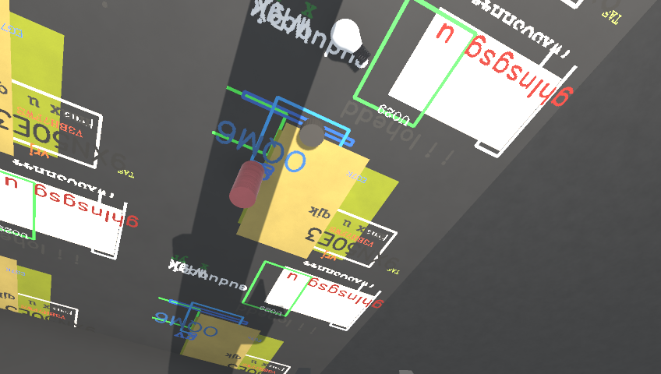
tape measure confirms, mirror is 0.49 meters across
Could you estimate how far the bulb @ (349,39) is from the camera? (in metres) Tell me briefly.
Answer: Close to 0.326 meters.
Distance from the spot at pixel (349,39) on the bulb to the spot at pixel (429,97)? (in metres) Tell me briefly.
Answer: Close to 0.114 meters.
